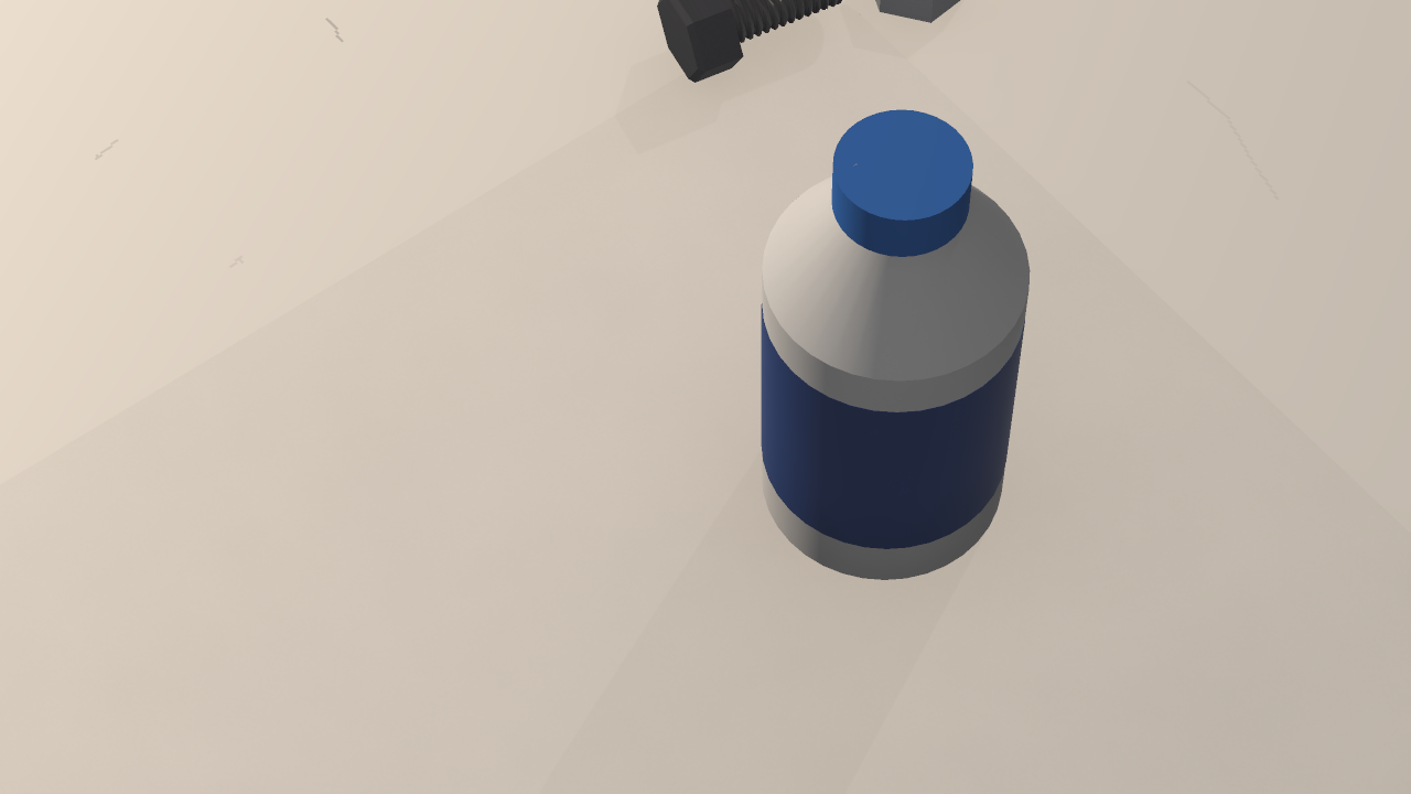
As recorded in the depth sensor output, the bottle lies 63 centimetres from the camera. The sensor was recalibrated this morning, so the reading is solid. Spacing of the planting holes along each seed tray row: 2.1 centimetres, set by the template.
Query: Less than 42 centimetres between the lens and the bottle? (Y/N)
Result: N.
